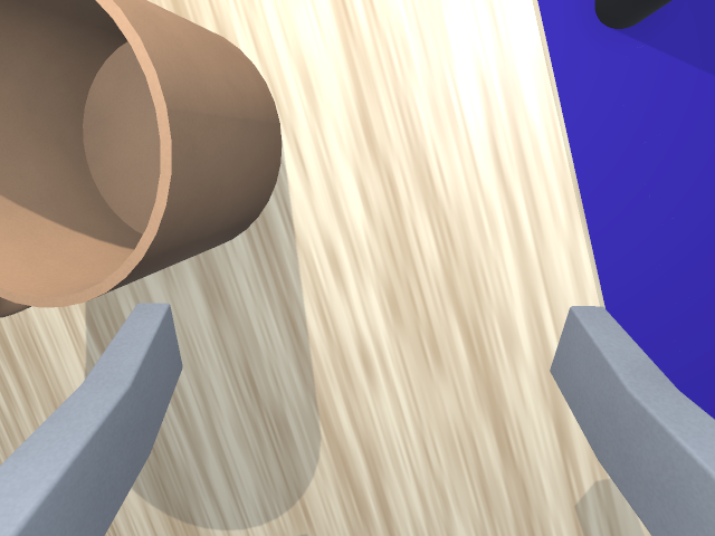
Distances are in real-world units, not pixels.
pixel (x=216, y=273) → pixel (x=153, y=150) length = 0.057 meters
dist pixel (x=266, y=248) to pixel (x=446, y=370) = 0.089 meters
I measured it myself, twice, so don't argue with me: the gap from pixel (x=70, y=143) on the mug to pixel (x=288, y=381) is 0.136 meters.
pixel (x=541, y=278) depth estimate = 0.186 meters
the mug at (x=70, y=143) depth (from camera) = 0.196 meters
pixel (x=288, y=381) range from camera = 0.216 meters
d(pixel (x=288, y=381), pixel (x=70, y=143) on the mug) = 0.136 meters
